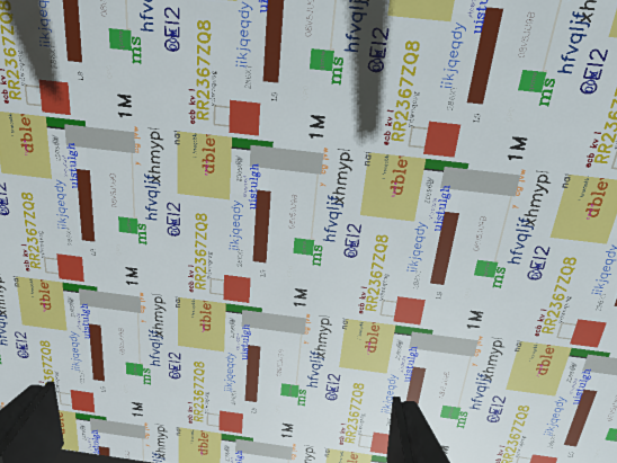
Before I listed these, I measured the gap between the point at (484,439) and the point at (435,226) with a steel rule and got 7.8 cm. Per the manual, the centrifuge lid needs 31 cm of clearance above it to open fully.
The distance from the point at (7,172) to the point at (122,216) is 3.5 cm.
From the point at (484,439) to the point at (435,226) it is 7.8 cm.
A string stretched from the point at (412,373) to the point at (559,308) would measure 4.8 cm.
